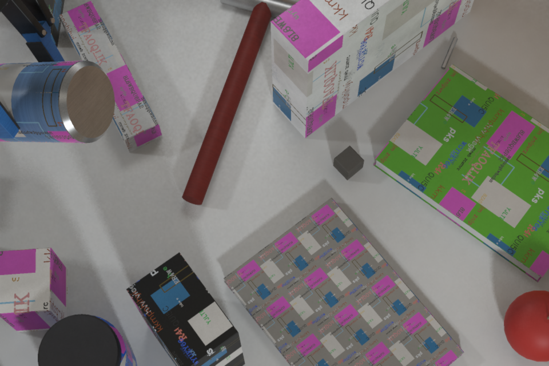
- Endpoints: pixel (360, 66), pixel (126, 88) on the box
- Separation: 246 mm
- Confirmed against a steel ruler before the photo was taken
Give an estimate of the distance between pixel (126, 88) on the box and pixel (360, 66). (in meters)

Taking depth into account, pixel (126, 88) on the box and pixel (360, 66) are 0.246 m apart.

